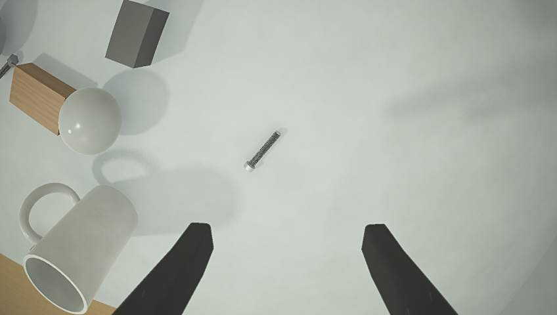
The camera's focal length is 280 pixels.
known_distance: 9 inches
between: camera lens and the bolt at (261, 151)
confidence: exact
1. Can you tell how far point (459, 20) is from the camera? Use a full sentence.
The distance between the lens and point (459, 20) is 7.5 inches.
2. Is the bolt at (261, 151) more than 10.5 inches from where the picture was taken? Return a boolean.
false
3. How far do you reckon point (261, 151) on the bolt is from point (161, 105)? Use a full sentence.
A straight line from point (261, 151) on the bolt to point (161, 105) would be 3.7 inches long.
